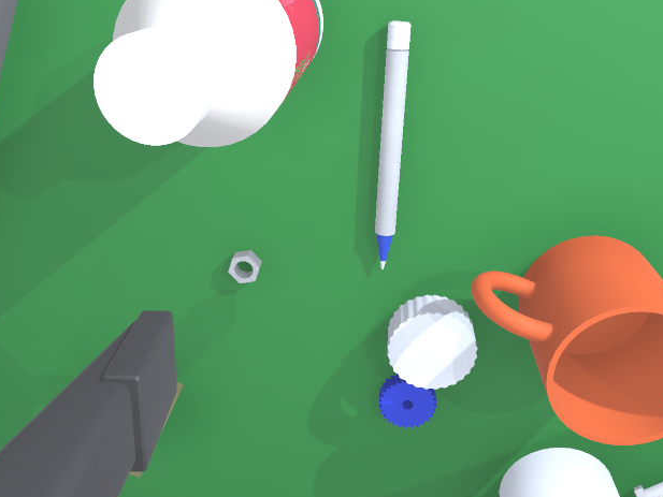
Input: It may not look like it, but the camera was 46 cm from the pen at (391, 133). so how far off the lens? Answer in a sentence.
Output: The camera is 46 cm from the pen at (391, 133).
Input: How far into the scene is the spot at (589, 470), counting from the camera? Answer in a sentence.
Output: It's 54.3 cm away.
